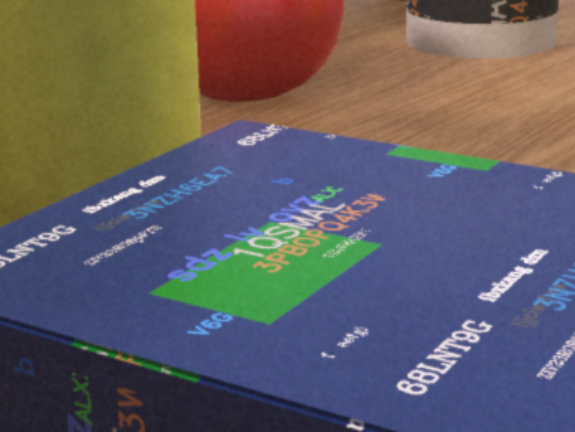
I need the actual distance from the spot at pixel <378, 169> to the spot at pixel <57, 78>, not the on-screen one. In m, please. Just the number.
0.087
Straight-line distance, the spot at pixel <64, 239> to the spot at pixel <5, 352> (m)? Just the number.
0.039
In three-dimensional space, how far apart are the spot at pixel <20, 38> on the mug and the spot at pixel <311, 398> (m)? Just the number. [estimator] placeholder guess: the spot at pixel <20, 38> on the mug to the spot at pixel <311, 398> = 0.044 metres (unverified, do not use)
0.157
